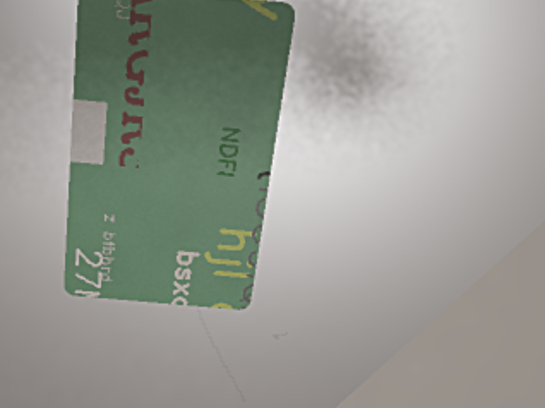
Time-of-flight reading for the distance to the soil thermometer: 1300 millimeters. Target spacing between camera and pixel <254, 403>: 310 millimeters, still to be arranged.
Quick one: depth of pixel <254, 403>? Roughly 246 millimeters
